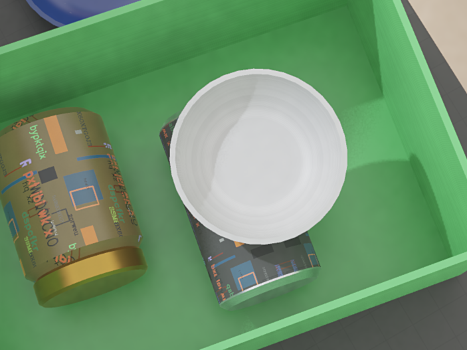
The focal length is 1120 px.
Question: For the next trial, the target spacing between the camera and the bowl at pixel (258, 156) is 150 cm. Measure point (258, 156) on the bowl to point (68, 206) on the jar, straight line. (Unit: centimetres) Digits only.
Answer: 11.5

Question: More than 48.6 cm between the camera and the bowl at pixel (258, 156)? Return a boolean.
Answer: True

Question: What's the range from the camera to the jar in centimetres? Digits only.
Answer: 65

